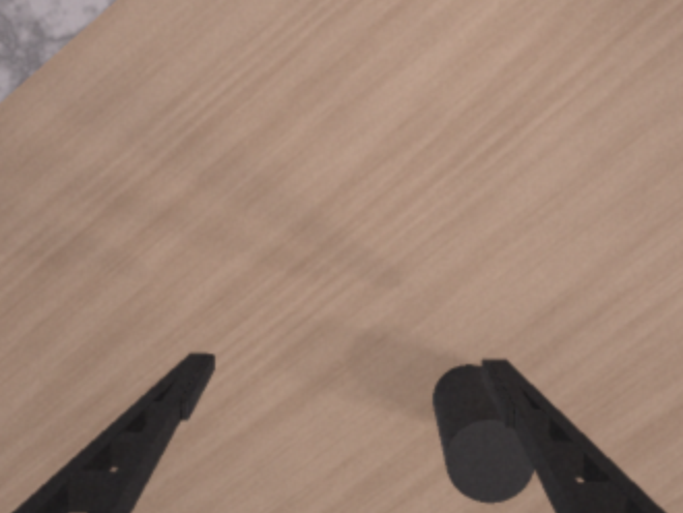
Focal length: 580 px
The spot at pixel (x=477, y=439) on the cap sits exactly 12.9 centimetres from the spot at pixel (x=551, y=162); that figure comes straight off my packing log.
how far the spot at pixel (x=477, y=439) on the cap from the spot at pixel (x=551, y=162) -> 12.9 centimetres
